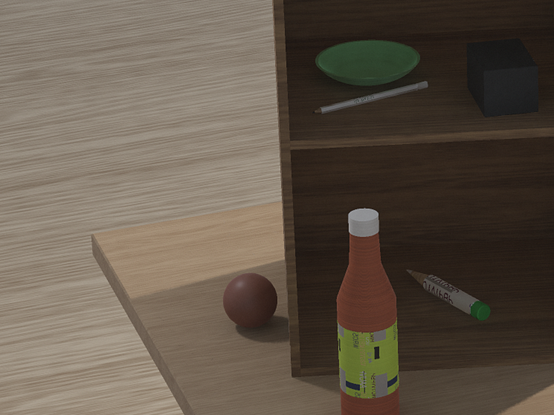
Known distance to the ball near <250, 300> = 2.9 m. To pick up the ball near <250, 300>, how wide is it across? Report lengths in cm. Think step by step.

Depth = 290.0 cm (from the question)
Endpoints: (223, 300), (277, 300)
Apparent size = 277 - 223 = 54 px
Focal length ≈ 2680 px
Real size = depth * apparent size / focal length = 290.0 * 54 / 2680 = 5.8 cm
